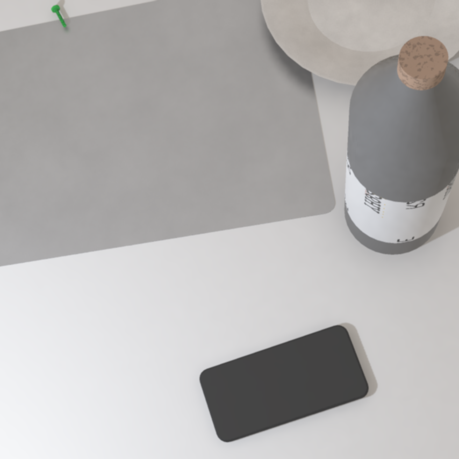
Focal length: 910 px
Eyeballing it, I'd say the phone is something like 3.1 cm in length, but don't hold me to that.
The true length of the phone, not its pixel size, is 14.3 cm.
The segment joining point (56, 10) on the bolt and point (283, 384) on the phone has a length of 46.5 cm.
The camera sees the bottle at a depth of 62.1 cm.
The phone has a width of 6.9 cm.
